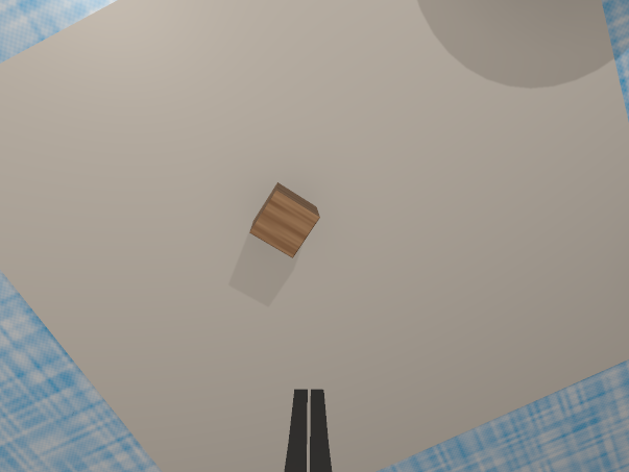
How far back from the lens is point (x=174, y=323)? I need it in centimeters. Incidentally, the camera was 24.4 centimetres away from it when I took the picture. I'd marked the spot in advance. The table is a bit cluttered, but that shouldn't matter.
The stated value is 24.4 centimetres.
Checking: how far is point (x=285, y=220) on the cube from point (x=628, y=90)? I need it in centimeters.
Straight line: 20.9 centimetres.
